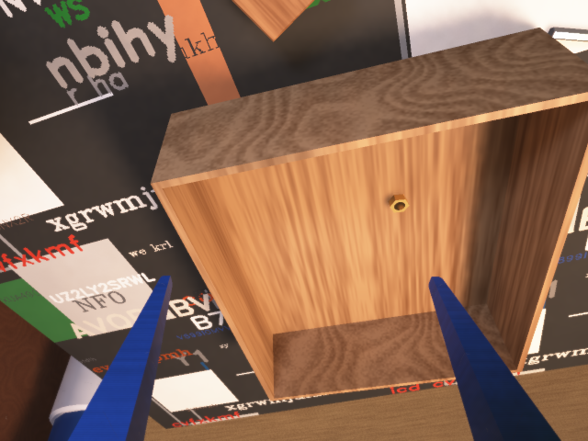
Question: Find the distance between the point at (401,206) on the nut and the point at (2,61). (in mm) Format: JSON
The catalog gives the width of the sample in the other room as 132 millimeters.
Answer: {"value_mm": 219}

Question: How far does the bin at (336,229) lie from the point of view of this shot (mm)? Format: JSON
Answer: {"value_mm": 273}

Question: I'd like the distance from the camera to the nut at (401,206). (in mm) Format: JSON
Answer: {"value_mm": 259}

